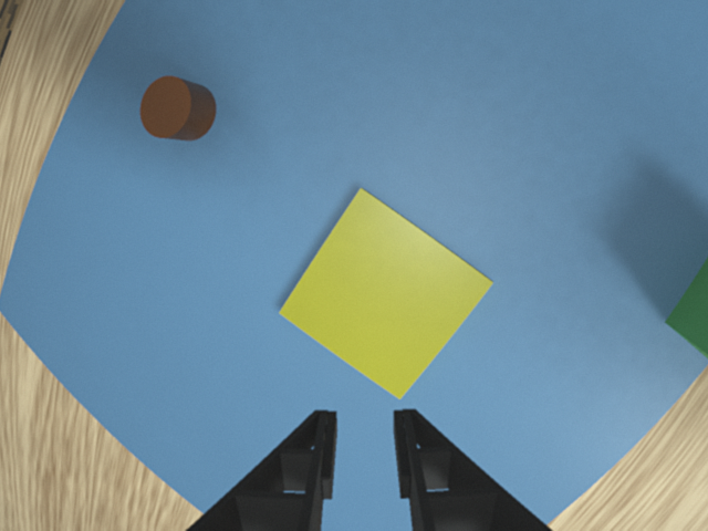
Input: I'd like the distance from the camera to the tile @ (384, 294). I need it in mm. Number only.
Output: 213
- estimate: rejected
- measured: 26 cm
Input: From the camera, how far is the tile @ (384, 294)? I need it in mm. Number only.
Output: 260
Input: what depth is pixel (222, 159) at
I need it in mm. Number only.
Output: 271
